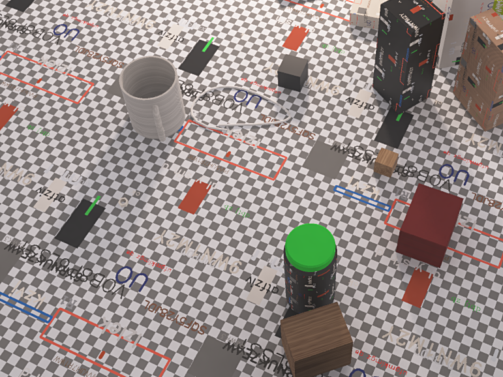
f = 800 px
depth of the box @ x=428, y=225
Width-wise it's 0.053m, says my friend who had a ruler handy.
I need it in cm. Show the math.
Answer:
Physical size = 5.3 cm (as stated)
Opposite edges: (405, 216), (452, 233)
Size in the image = sqrt((452 - 405)^2 + (233 - 216)^2) = 50 px
Depth = focal length * physical size / size in the image = 800 * 5.3 / 50 = 84.8 cm
